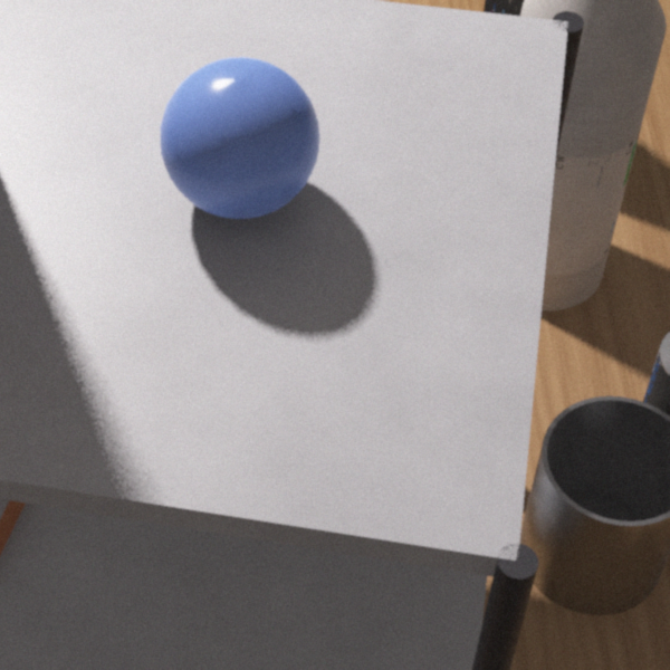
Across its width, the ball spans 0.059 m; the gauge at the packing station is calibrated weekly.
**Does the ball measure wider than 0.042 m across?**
yes

